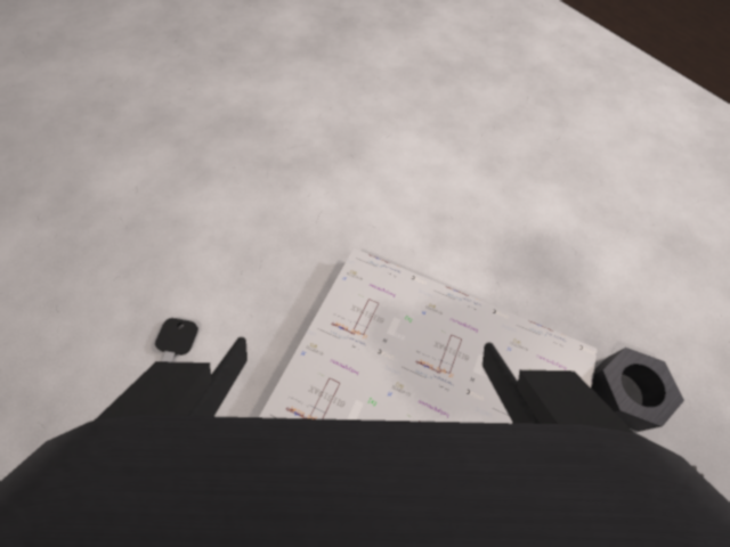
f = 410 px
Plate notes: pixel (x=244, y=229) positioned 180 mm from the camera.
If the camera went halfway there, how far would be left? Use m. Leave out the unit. 0.09
